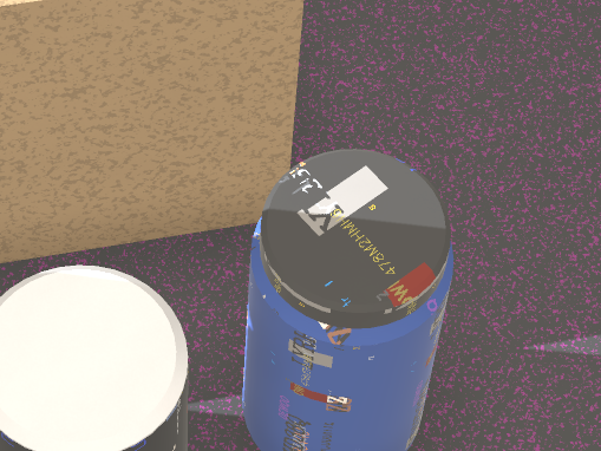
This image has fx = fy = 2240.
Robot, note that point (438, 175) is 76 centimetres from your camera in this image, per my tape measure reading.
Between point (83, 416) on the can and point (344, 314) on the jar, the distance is 8 centimetres.
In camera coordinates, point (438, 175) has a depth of 76 centimetres.
